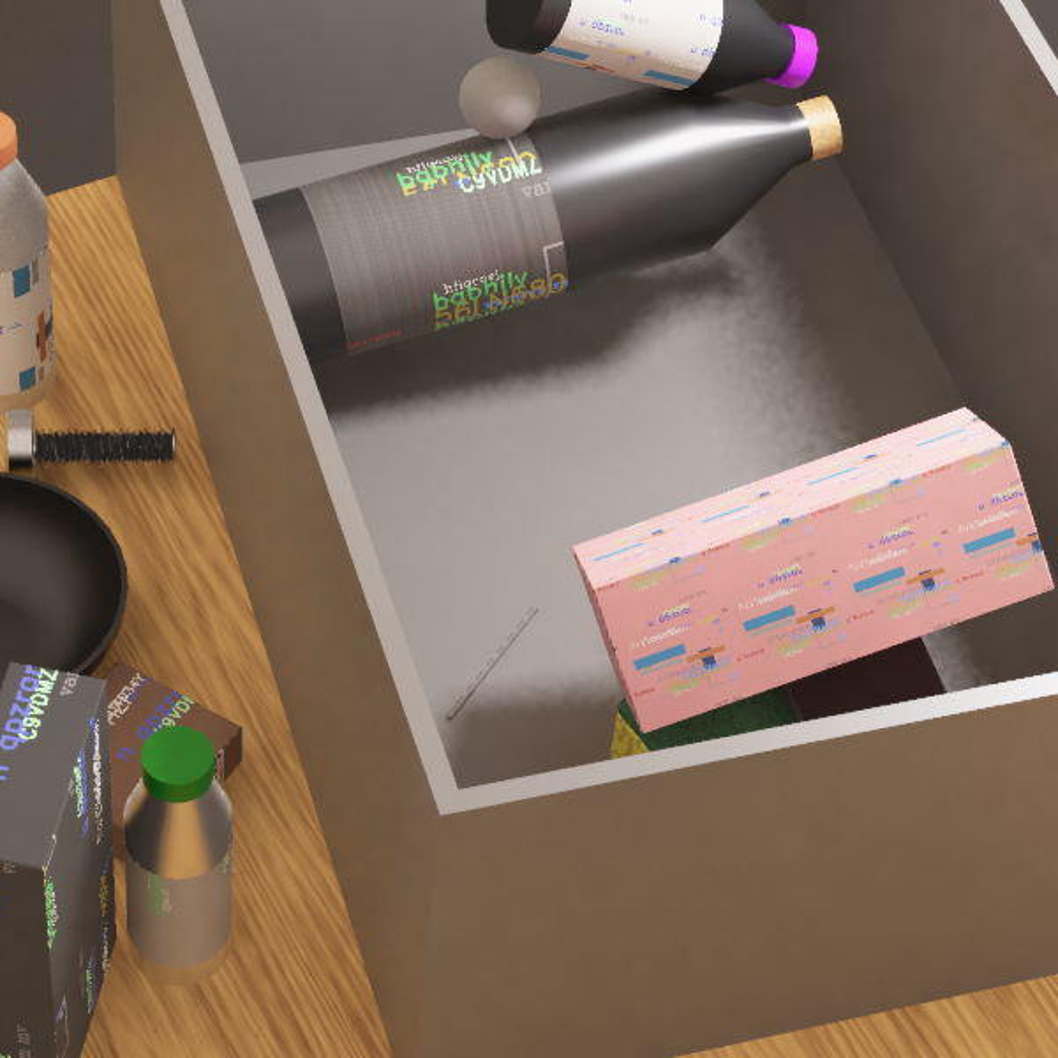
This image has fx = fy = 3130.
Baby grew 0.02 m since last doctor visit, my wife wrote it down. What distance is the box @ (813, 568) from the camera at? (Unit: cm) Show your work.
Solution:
Actual span ≈ 19.5 cm
Opposite edges: (603, 641), (1024, 492)
Span in the image = sqrt((1024 - 603)^2 + (641 - 492)^2) = 447 px
Depth = focal length * actual span / span in the image = 3130 * 19.5 / 447 = 136.5 cm
